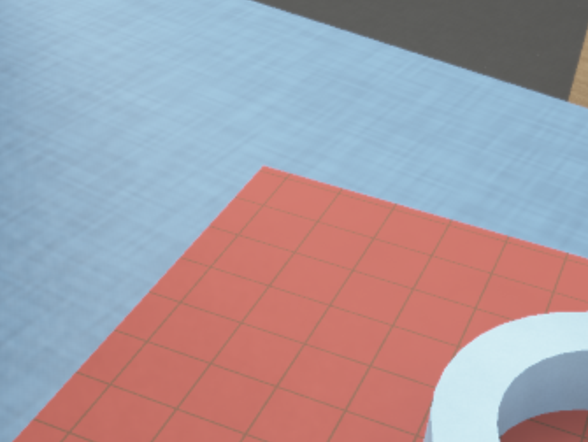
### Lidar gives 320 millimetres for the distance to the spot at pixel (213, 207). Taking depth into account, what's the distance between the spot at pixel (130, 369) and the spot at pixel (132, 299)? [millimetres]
About 29 millimetres

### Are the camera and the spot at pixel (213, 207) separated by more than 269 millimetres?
Yes

